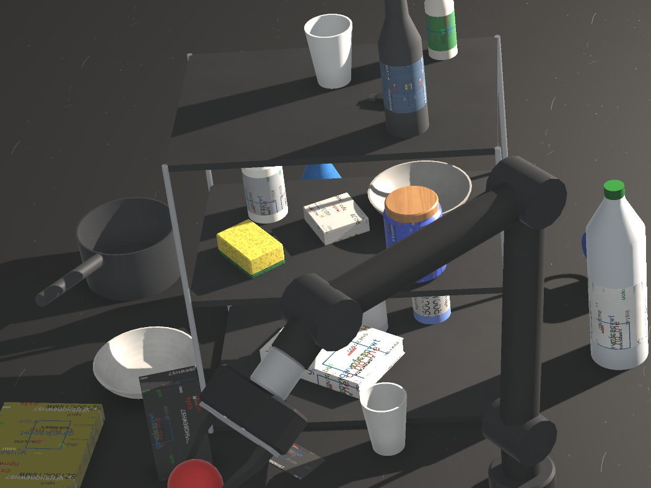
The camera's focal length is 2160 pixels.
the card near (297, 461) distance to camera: 321 centimeters
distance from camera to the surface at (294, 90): 315 centimeters
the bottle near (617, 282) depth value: 322 centimeters
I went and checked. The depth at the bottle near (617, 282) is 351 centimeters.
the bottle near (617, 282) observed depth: 351 centimeters
